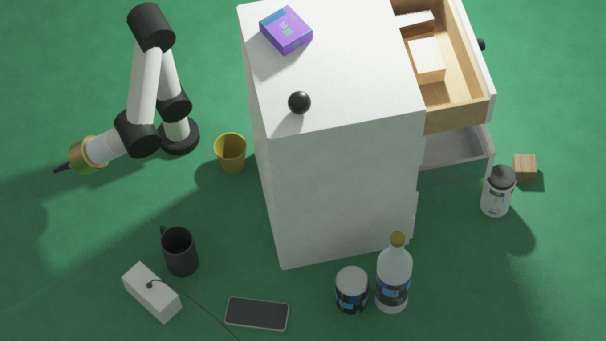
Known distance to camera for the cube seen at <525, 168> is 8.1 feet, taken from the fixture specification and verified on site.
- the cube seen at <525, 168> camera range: 8.1 feet
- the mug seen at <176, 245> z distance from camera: 7.9 feet
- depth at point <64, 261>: 8 feet
